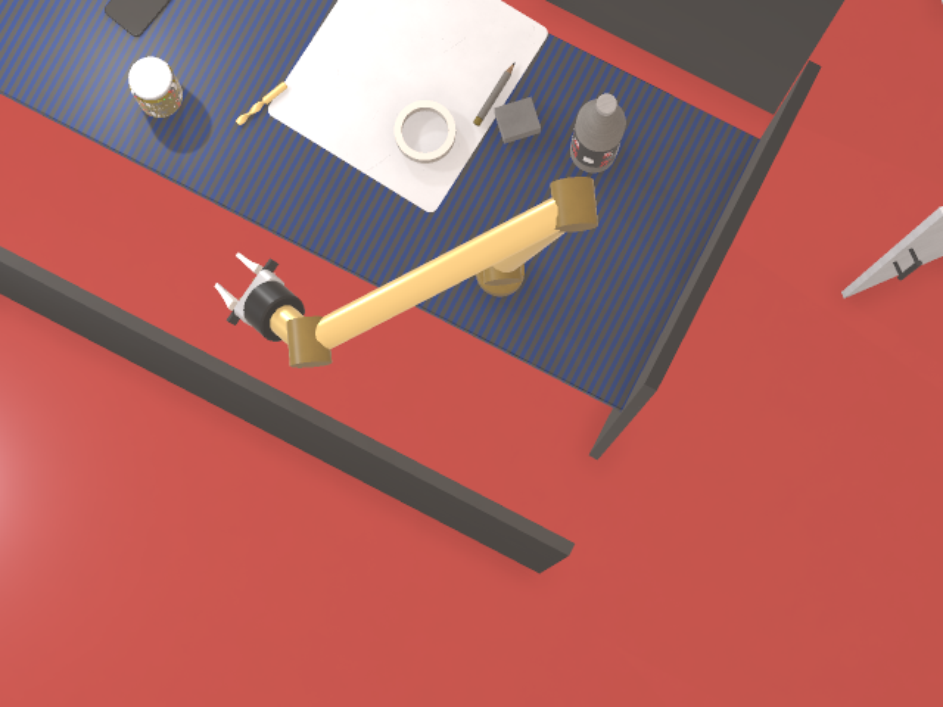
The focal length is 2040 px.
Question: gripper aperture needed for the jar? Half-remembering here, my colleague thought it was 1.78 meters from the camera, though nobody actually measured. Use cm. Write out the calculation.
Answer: Distance from the camera: about 320.9 cm
Edges: (135, 96), (175, 77)
Apparent size = sqrt((175 - 135)^2 + (96 - 77)^2) = 44 px
Physical size = distance from the camera * apparent size / focal length = 320.9 * 44 / 2040 = 6.9 cm
